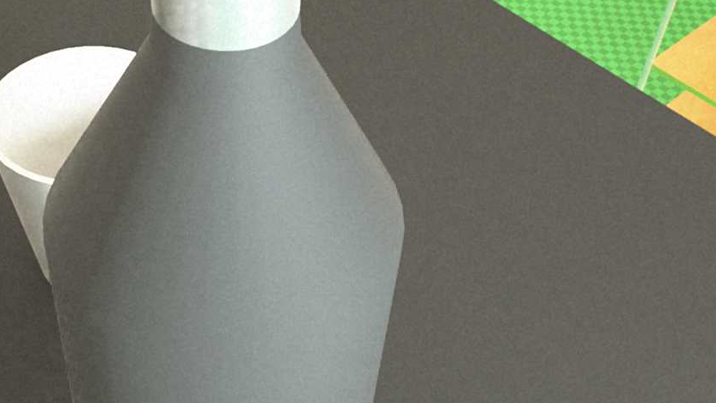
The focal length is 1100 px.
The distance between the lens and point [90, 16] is 68.2 centimetres.
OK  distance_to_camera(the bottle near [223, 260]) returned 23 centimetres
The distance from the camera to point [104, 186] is 23.5 centimetres.
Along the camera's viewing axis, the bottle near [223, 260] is 23 centimetres out.
